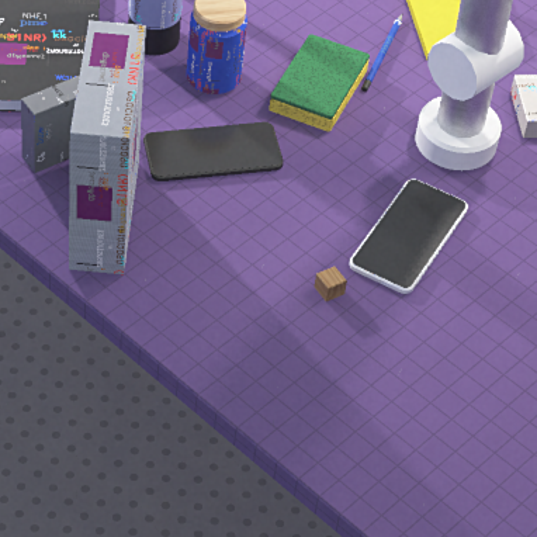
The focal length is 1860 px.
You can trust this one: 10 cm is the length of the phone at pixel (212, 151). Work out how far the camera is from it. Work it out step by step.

Physical size ≈ 10.0 cm (given)
Endpoints: (148, 157), (276, 145)
Apparent size = √((276 − 148)² + (157 − 145)²) = 129 px
Distance from the camera = focal length × physical size / apparent size = 1860 × 10.0 / 129 = 144.2 cm
